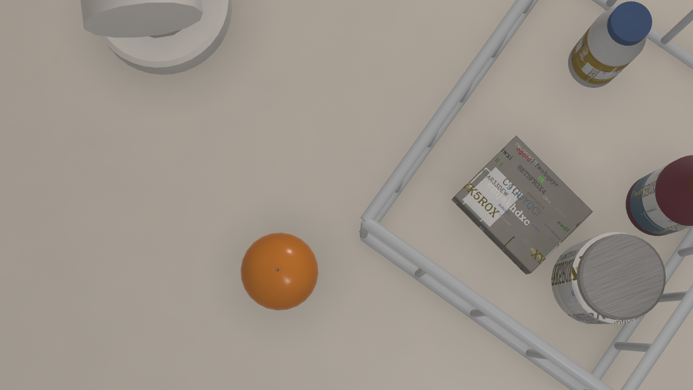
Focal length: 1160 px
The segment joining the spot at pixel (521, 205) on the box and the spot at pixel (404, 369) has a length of 0.16 m.
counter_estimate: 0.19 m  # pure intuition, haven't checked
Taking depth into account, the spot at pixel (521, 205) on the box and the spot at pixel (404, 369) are 0.16 m apart.
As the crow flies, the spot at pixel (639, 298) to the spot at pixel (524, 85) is 0.22 m.
